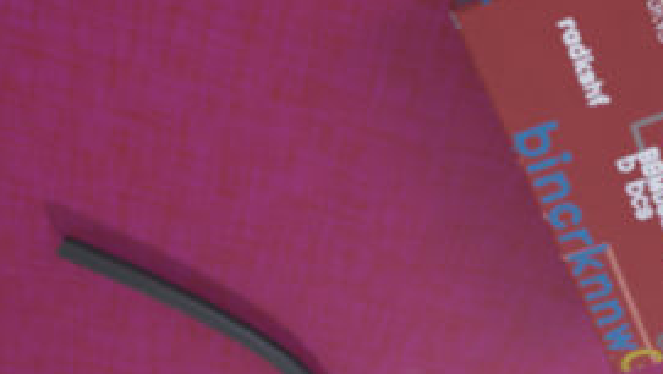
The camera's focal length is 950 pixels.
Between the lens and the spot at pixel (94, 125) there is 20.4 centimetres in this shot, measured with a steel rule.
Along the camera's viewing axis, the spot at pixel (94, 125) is 20.4 centimetres out.
